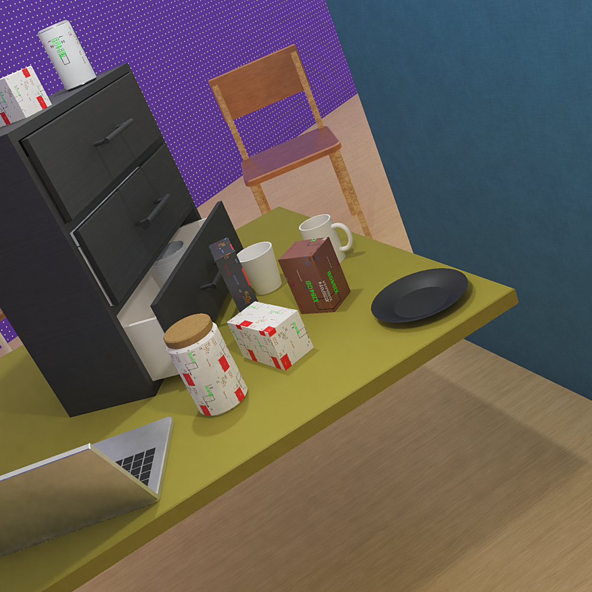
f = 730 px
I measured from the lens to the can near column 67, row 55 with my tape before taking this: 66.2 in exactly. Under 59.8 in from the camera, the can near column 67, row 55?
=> No
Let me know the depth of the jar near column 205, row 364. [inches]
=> Approx. 53.2 in
